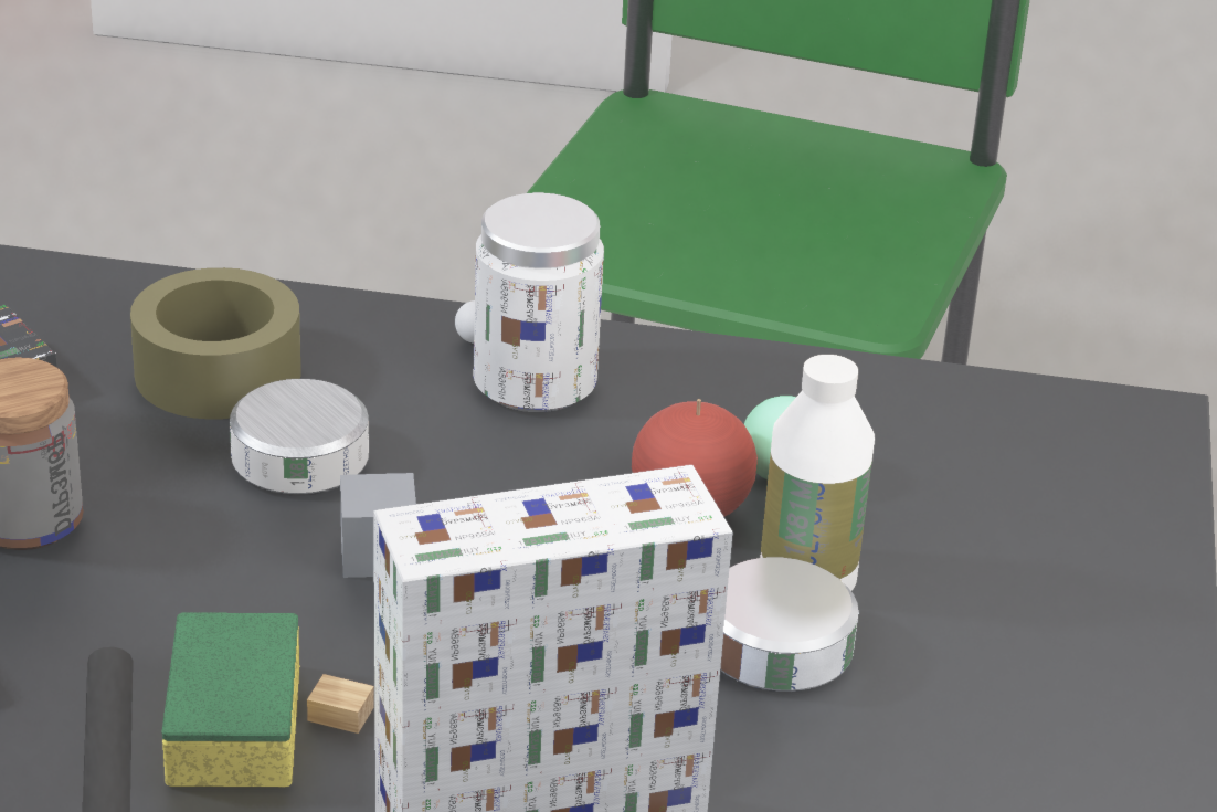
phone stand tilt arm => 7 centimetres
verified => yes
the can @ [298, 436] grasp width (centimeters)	8
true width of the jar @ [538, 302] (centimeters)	8
